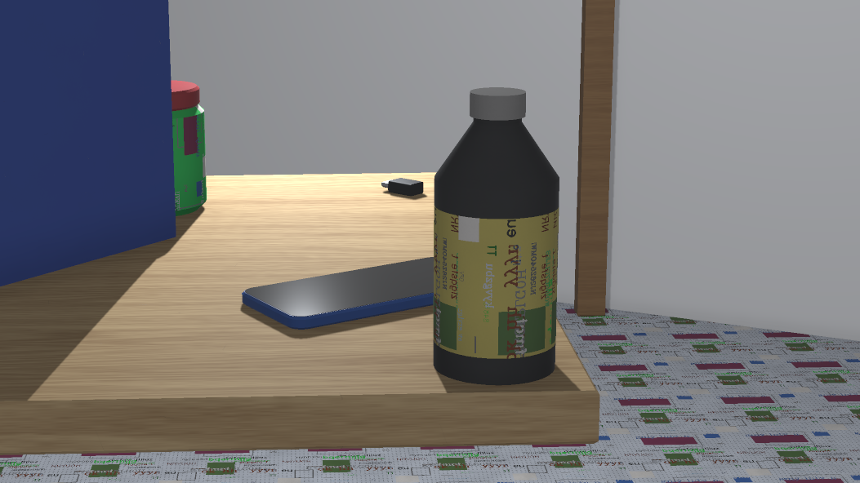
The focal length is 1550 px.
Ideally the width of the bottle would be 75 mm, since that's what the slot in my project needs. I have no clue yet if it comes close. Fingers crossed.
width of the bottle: 66 mm
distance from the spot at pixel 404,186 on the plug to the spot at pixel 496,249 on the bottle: 468 mm
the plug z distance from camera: 1277 mm
